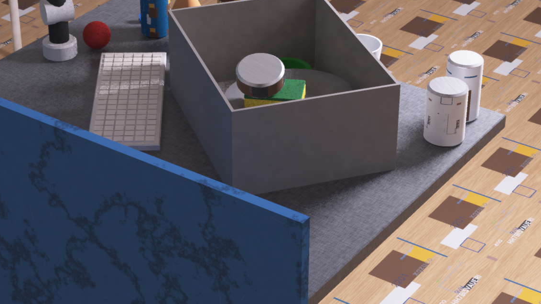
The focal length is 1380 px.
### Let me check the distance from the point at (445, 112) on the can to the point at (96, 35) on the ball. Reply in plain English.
Close to 0.75 m.

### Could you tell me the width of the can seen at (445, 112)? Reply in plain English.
My estimate is 0.07 m.

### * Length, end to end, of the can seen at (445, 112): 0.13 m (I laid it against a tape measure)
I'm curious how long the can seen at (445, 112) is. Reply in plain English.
0.13 m.

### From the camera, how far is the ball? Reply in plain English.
The camera is 2.86 m from the ball.

